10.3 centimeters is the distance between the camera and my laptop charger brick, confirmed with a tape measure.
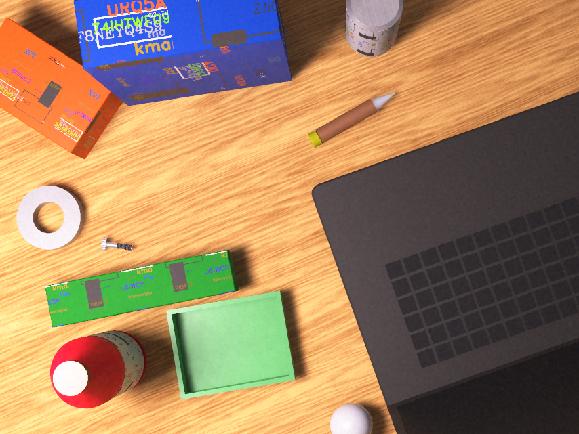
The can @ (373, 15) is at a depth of 110.5 centimeters.
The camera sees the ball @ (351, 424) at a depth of 117.7 centimeters.
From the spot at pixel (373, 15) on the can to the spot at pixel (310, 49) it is 14.7 centimeters.
